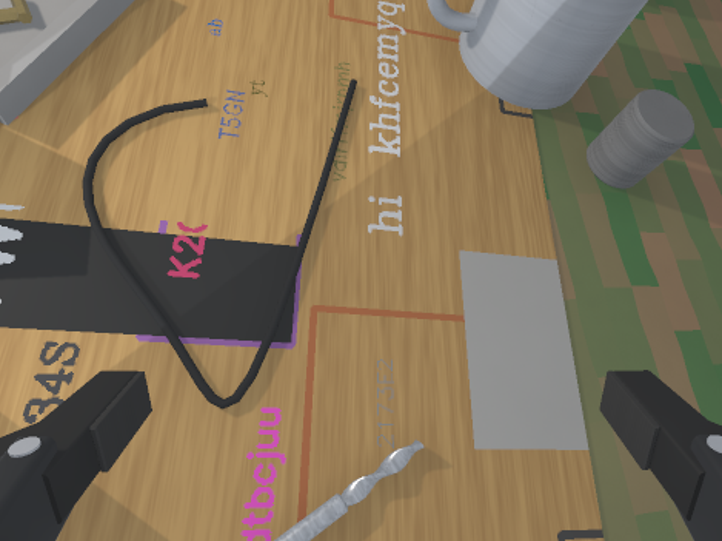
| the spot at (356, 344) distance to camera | 21.1 centimeters. |
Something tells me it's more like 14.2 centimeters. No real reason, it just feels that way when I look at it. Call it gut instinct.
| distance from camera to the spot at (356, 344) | 21.1 centimeters. |
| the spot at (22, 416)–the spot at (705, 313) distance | 32.9 centimeters. |
